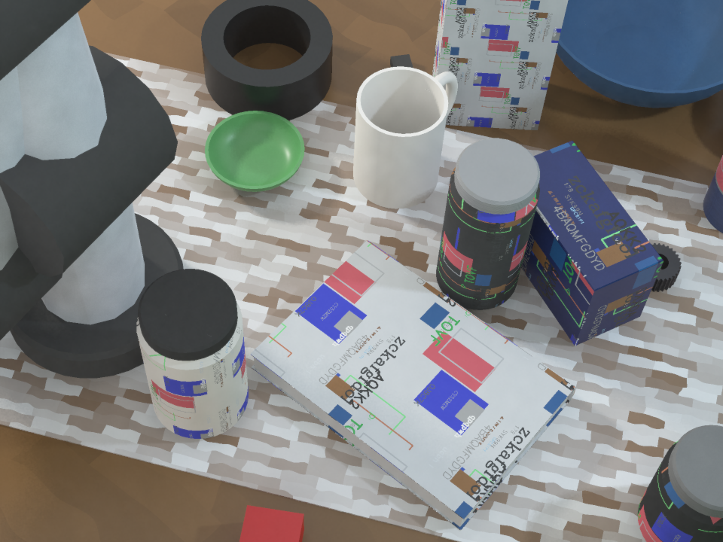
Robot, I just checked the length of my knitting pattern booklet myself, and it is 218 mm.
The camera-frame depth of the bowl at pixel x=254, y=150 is 1098 mm.
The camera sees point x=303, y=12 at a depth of 1129 mm.
